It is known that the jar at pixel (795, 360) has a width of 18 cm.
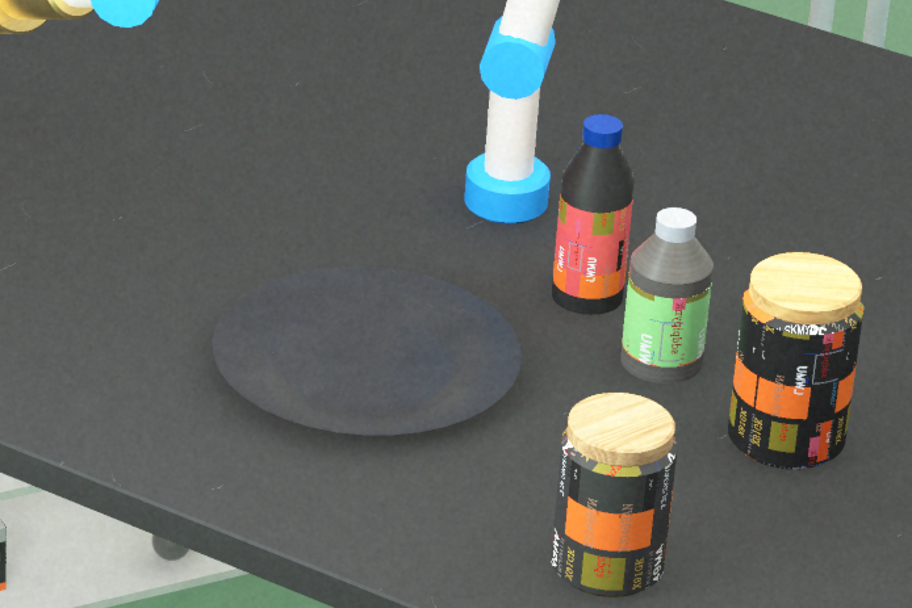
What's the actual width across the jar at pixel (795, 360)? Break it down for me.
Actual span ≈ 18.0 cm, as given
No estimate is needed, so the answer is 18.0 cm.
